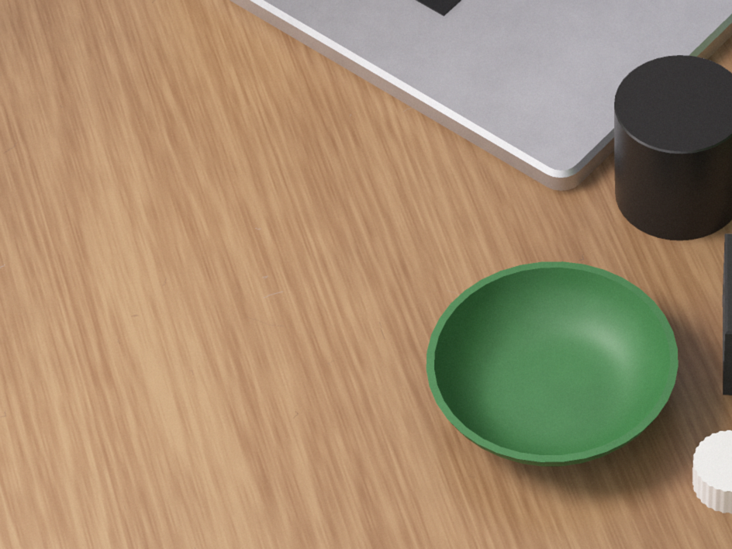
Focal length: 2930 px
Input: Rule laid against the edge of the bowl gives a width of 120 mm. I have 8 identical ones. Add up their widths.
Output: 960 mm
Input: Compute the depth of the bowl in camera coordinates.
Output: 1435 mm
